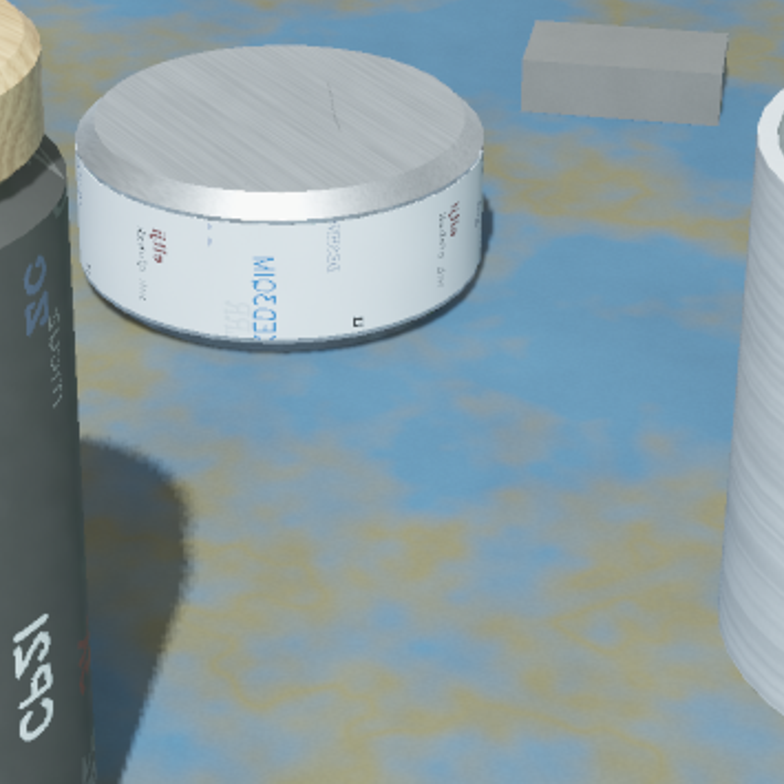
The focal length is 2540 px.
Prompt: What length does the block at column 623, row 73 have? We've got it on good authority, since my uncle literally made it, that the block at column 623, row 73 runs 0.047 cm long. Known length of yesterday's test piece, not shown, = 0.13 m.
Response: 0.047 cm can't be right. It looks like about 0.047 m.

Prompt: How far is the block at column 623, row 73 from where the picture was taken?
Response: 0.605 m

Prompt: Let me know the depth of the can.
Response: 0.491 m

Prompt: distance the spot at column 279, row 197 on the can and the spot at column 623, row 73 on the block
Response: 0.144 m

